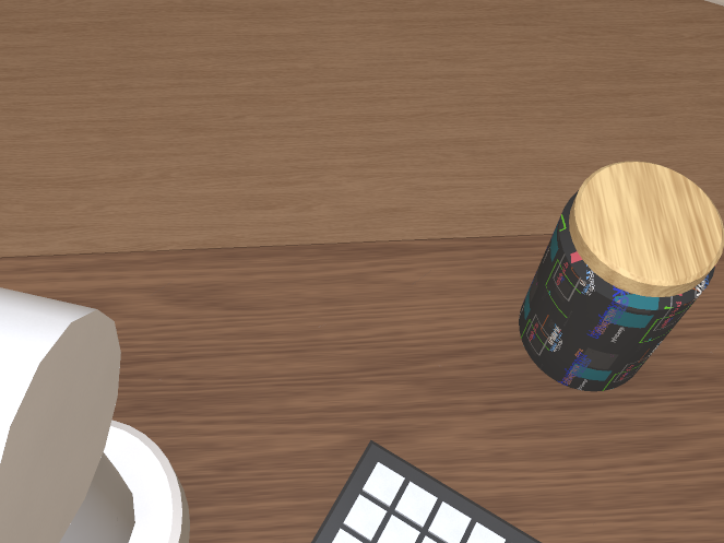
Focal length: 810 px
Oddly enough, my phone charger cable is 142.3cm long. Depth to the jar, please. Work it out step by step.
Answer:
True size ~ 7.2 cm
Endpoints: (556, 226), (675, 323)
Size in the image = sqrt((675 - 556)**2 + (323 - 226)**2) = 154 px
Depth = focal length * true size / size in the image = 810 * 7.2 / 154 = 37.9 cm
